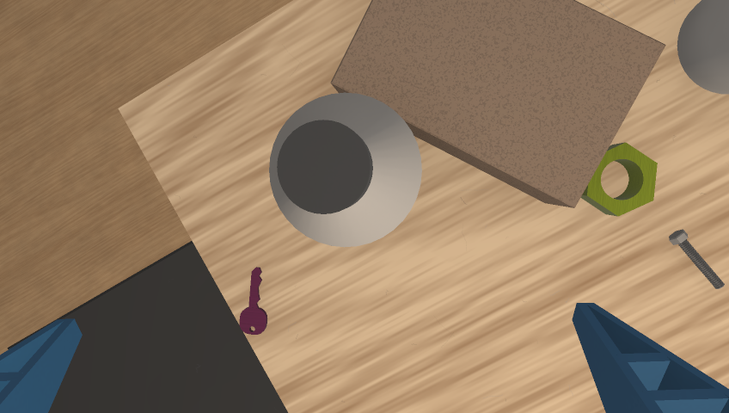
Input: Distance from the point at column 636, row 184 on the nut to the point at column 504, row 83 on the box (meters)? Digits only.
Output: 0.115
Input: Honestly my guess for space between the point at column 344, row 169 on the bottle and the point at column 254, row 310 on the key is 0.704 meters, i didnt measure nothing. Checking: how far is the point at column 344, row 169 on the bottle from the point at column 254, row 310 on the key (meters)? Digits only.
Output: 0.213
